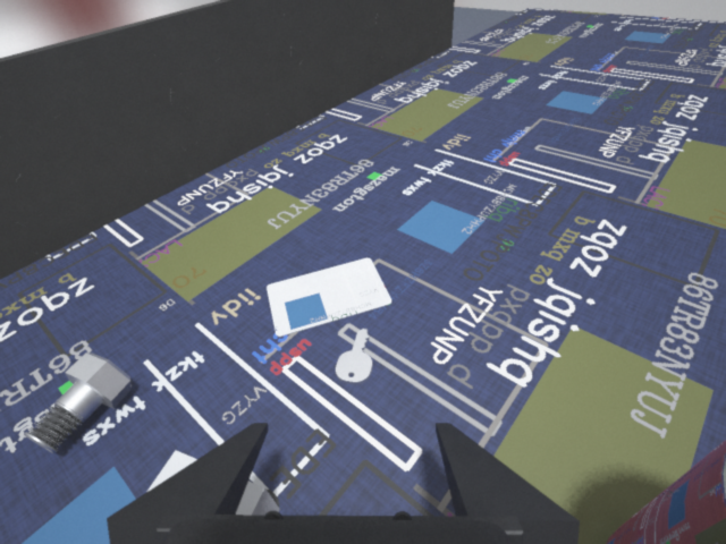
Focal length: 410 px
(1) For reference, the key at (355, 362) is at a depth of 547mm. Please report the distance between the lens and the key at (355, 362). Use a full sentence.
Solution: Relative to the camera, the key at (355, 362) sits at a depth of 547mm.
